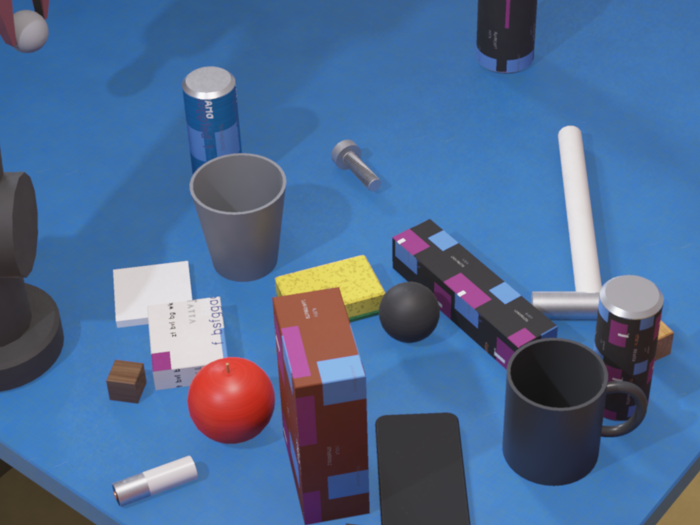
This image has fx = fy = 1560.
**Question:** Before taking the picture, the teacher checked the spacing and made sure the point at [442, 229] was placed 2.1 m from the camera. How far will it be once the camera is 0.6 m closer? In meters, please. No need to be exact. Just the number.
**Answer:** 1.5

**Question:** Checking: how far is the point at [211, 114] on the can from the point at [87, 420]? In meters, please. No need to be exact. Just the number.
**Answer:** 0.4

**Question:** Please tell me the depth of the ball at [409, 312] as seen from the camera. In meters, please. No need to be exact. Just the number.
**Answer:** 1.9

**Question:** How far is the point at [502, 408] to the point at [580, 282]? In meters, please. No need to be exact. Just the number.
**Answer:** 0.2

